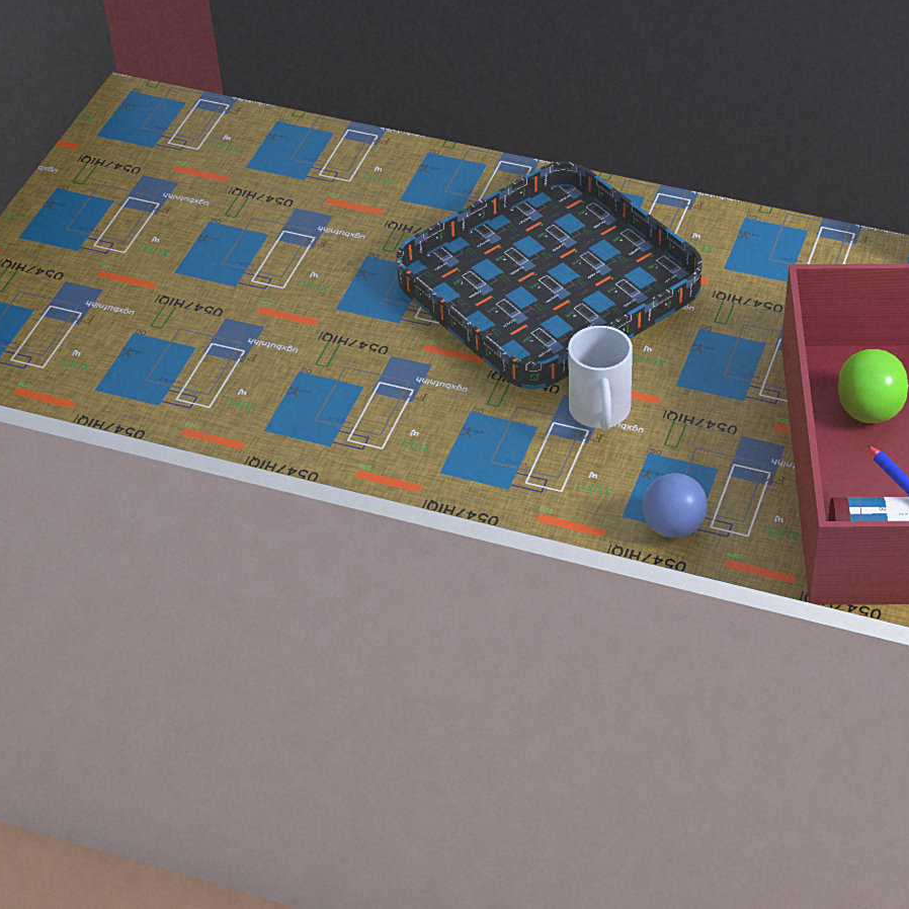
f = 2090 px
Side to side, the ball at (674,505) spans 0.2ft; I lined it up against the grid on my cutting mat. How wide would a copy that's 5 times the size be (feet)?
1ft

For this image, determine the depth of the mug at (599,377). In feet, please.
6.8ft

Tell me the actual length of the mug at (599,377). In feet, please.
0.3ft

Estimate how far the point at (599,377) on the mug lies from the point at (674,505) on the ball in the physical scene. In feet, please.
0.6ft

